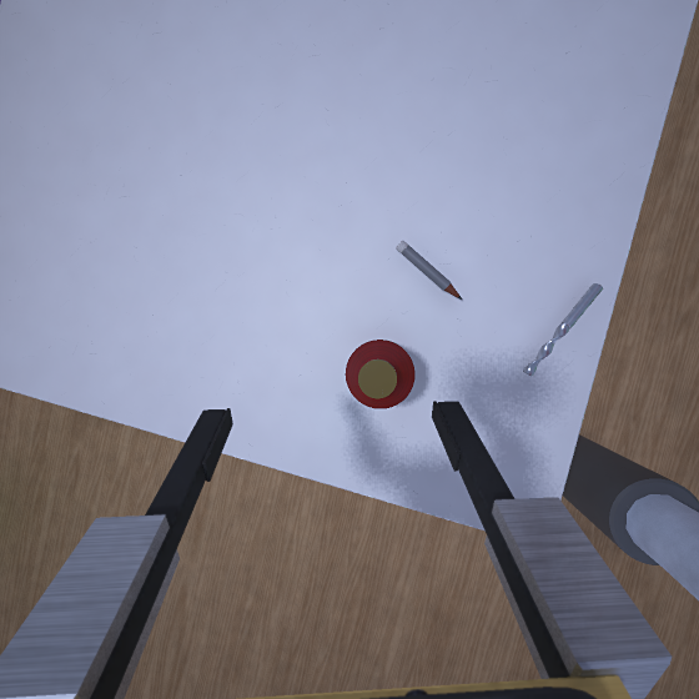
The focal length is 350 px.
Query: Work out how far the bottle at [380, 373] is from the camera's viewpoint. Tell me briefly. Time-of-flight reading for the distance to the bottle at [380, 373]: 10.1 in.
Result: 10.1 in.
